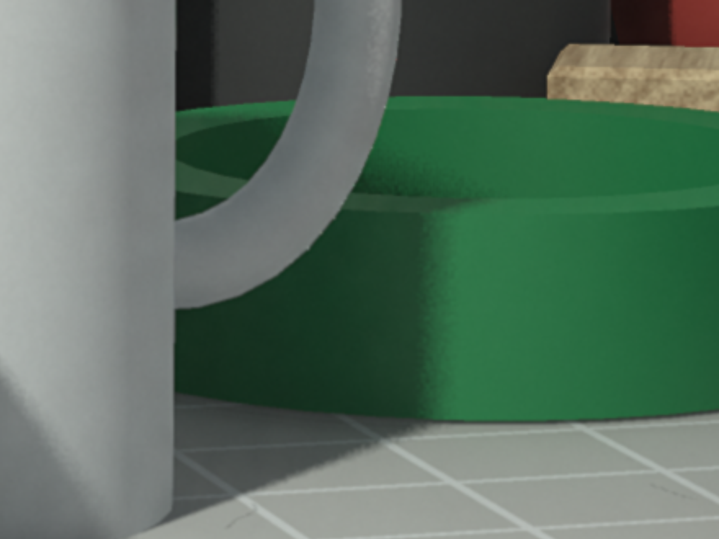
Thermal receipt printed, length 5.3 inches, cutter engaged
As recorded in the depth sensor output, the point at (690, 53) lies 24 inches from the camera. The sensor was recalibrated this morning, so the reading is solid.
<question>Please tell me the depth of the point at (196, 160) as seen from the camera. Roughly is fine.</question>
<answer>22 inches</answer>
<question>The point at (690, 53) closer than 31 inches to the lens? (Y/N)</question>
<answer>Y</answer>
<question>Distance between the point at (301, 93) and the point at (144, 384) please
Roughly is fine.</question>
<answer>2 inches</answer>
